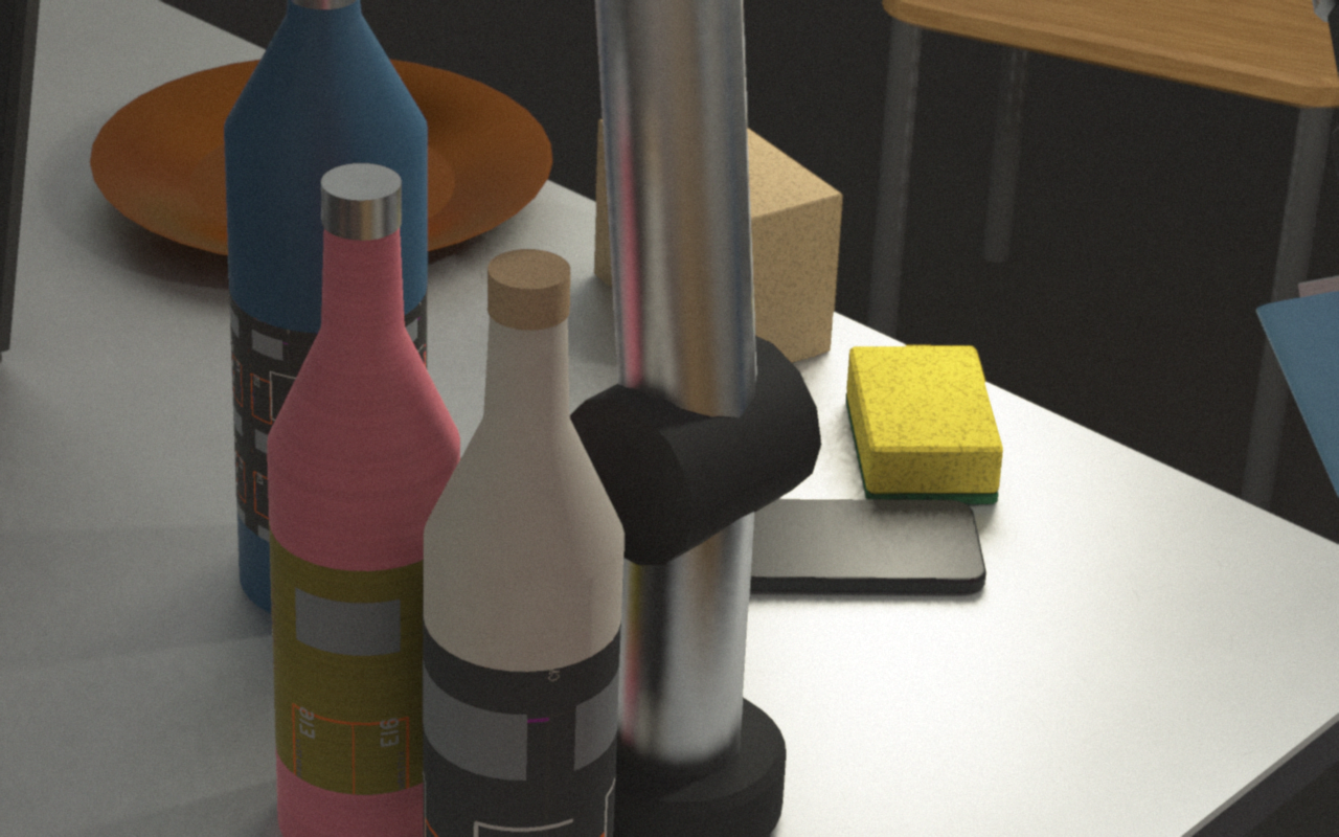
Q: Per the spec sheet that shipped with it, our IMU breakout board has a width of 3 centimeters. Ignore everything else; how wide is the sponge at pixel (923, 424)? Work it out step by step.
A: Distance ≈ 164.1 cm
Opposite edges: (850, 425), (996, 425)
Apparent size = 996 - 850 = 146 px
Focal length ≈ 3310 px
Real size = distance · apparent size / focal length = 164.1 · 146 / 3310 = 7.2 cm
